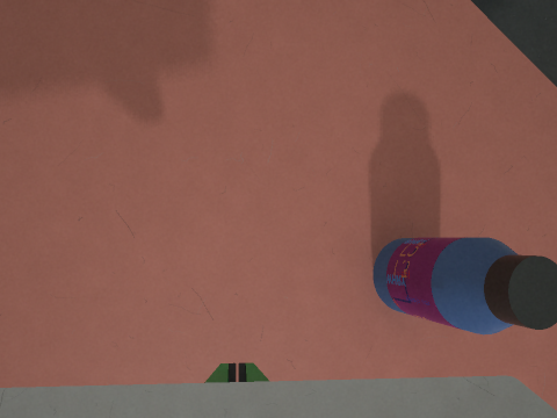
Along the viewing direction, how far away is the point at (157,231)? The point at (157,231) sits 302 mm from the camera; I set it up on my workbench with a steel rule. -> Depth: 302 mm.
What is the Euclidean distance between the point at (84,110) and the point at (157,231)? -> 98 mm
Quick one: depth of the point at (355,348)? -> The camera is 341 mm from the point at (355,348).
